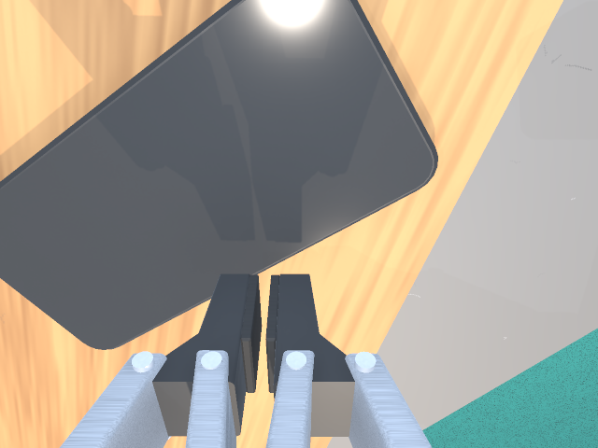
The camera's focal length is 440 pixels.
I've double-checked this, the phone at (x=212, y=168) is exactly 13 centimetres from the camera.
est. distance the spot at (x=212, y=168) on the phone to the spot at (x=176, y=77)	3 centimetres
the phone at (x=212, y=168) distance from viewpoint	13 centimetres
